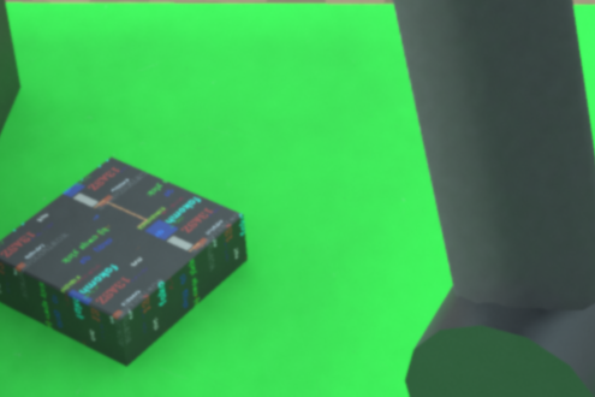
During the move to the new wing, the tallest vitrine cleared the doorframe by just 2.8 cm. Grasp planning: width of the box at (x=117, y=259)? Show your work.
Depth: about 74.9 cm
Edge pixels: (40, 323), (189, 191)
Size in pixels = sqrt((189 - 40)^2 + (323 - 191)^2) = 199 px
Focal length: about 1680 px
Actual size = depth * size in pixels / focal length = 74.9 * 199 / 1680 = 8.9 cm
